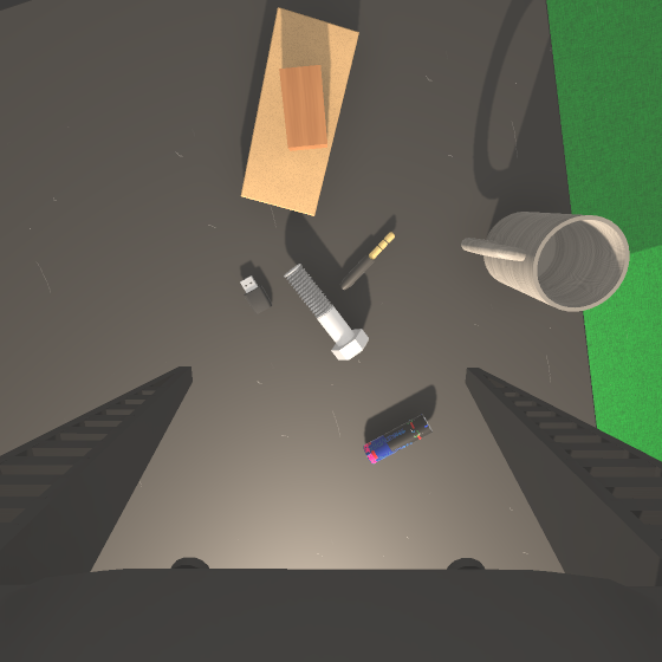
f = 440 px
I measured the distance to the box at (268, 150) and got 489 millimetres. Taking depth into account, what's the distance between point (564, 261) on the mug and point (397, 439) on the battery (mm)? around 304 millimetres
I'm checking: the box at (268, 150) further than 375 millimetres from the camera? yes
